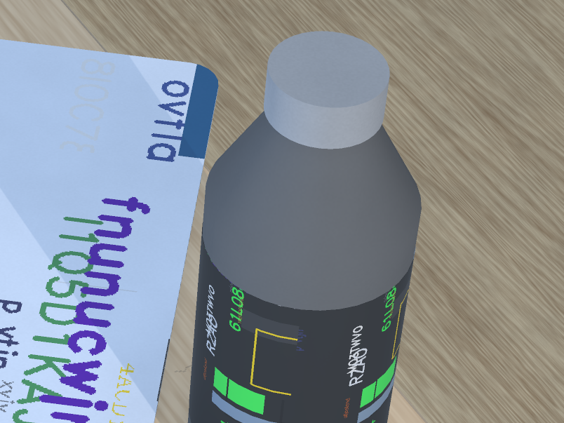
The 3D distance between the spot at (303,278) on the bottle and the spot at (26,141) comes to 196 mm.
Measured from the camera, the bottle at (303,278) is 563 mm away.
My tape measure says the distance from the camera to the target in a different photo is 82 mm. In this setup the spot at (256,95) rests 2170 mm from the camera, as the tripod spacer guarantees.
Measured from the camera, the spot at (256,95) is 2170 mm away.
